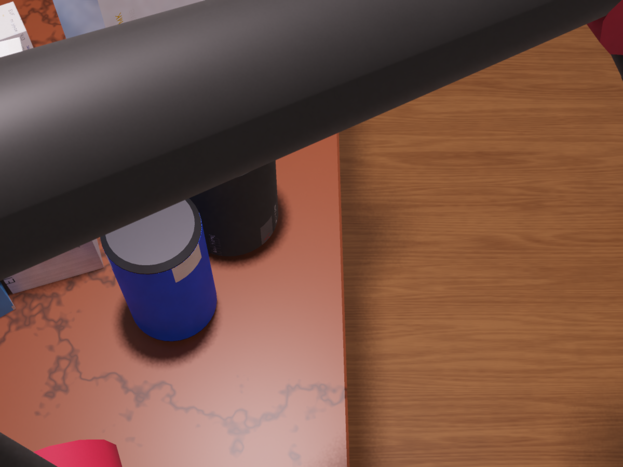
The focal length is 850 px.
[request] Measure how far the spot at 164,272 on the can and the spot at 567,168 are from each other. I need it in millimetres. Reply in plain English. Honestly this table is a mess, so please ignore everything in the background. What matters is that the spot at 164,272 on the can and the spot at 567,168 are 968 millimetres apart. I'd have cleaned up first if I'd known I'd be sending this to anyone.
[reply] 968 millimetres, as you mentioned.
